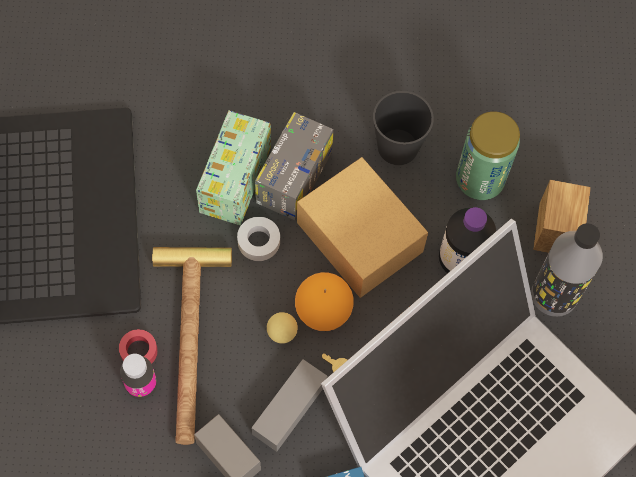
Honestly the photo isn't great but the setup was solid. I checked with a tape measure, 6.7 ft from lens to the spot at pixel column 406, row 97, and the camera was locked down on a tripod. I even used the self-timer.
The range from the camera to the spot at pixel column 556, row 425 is 6.3 ft.
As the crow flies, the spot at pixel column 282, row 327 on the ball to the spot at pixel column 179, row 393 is 0.6 ft.
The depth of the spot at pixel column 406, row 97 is 6.7 ft.
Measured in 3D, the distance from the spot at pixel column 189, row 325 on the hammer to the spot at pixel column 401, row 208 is 1.2 ft.
